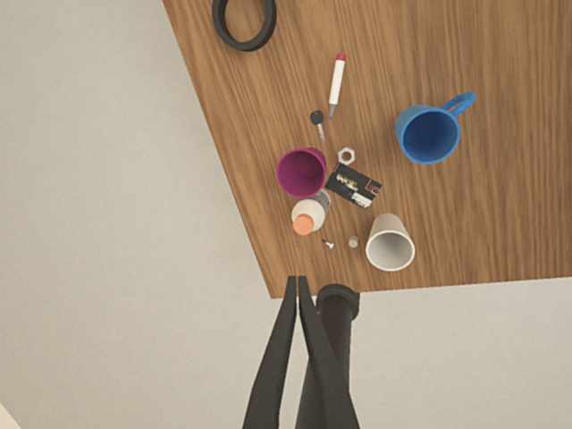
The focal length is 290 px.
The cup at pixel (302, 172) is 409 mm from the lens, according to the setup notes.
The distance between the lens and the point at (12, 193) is 1493 mm.
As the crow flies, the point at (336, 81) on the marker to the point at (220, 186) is 853 mm.
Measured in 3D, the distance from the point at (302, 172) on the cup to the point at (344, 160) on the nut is 62 mm.
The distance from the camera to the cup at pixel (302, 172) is 409 mm.
